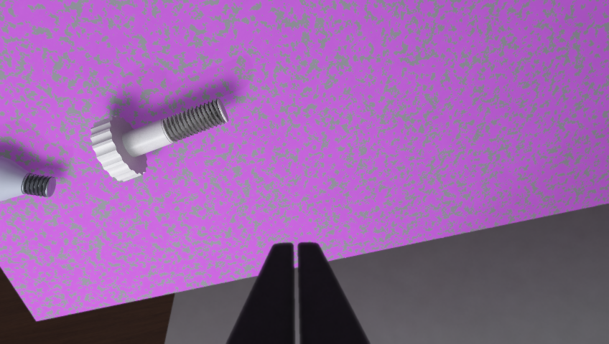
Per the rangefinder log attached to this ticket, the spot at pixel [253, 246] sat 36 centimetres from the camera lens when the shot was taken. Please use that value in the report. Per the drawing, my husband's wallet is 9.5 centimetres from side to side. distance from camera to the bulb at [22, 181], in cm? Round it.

The camera sees the bulb at [22, 181] at a depth of 27 centimetres.

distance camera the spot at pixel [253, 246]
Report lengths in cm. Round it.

The scene depth at the spot at pixel [253, 246] is 36 centimetres.

